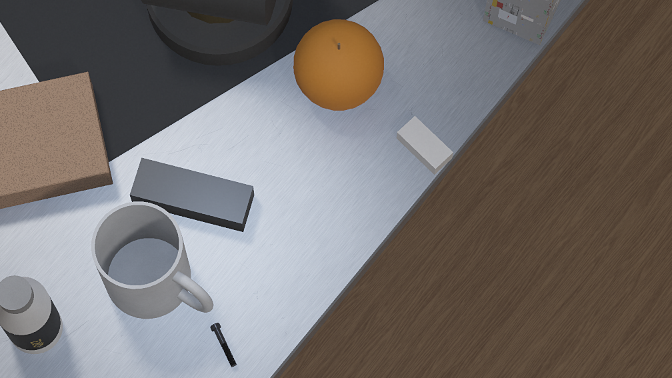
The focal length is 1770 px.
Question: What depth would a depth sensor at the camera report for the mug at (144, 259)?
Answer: 1.6 m

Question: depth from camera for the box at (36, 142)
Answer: 1.6 m

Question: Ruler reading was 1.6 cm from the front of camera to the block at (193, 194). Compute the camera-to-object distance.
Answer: I think there's been a mix-up: it looks like 1.6 m, not 1.6 cm.

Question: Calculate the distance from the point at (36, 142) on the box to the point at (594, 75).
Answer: 1.2 m

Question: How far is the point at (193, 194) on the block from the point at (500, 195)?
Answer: 1 m

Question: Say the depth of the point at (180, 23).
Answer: 1.7 m

